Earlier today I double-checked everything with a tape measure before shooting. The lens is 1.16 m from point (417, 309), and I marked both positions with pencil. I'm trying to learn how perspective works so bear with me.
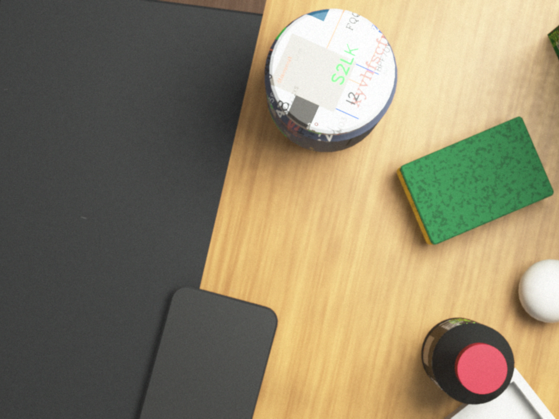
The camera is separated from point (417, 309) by 1.16 m.
